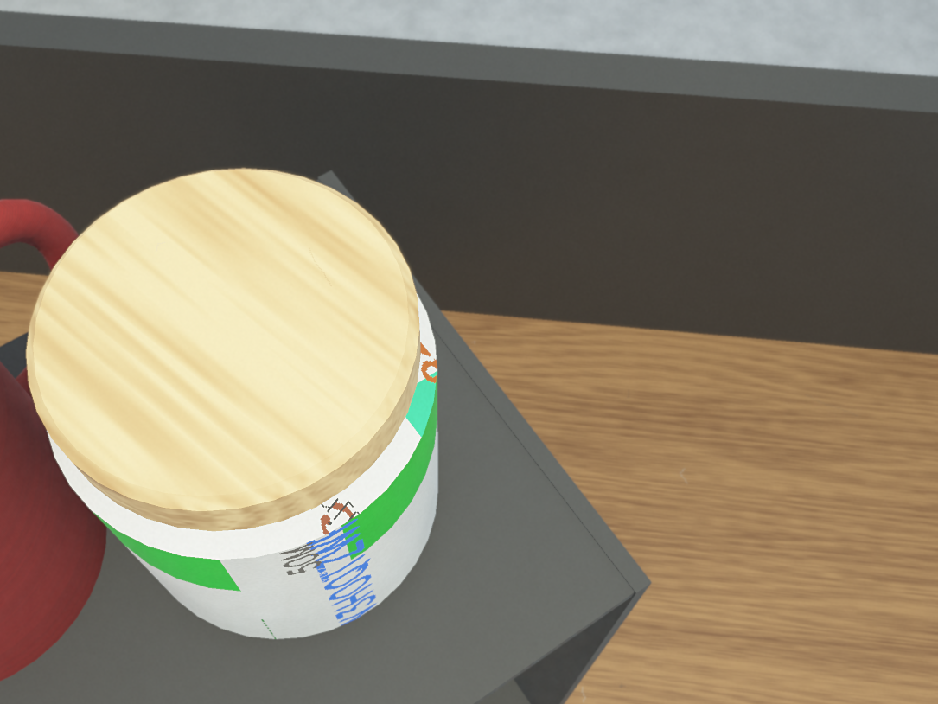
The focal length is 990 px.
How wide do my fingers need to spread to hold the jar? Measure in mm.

Around 77 mm

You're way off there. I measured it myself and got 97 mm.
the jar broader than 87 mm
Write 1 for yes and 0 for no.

1

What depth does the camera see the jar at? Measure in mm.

Around 221 mm

